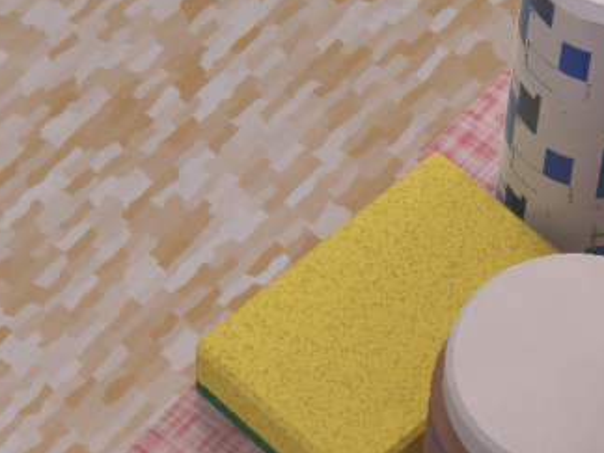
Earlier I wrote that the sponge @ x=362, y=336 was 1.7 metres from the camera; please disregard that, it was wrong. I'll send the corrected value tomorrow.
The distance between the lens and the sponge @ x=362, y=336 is 0.99 metres.
